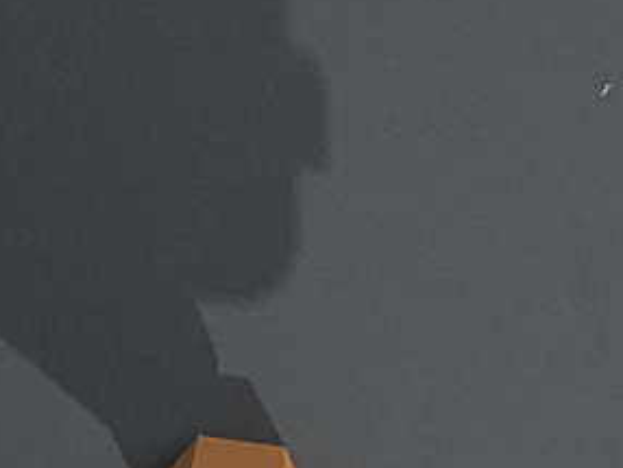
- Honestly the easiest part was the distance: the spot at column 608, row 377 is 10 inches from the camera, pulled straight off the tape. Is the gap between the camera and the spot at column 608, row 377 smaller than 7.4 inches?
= No.
